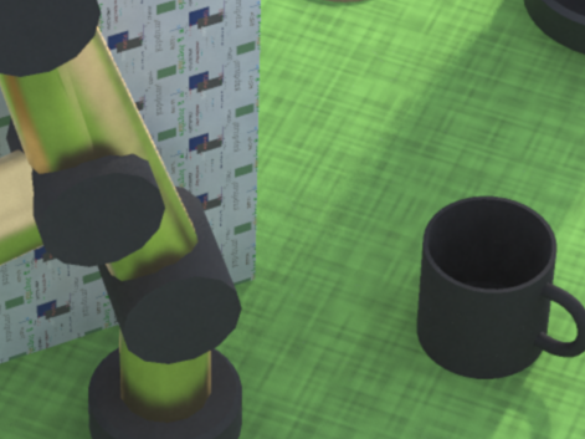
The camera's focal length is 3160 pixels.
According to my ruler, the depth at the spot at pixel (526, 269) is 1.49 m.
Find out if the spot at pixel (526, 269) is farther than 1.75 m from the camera No
